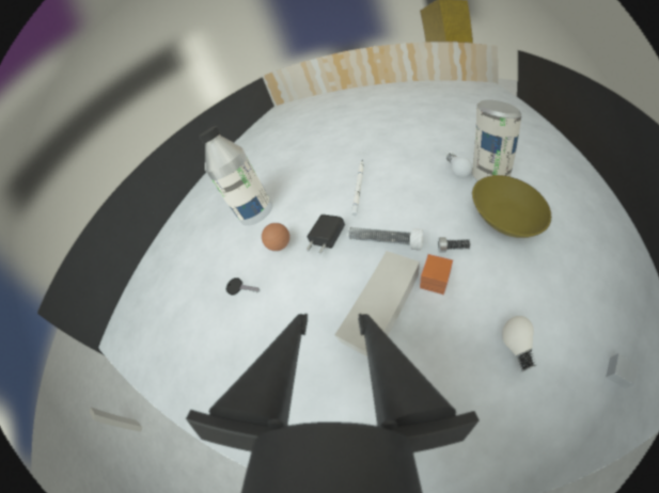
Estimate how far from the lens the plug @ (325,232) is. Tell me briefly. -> Along the camera's viewing axis, the plug @ (325,232) is 293mm out.
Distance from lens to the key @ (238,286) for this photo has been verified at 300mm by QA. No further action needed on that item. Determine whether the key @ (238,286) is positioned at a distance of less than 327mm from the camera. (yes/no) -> yes
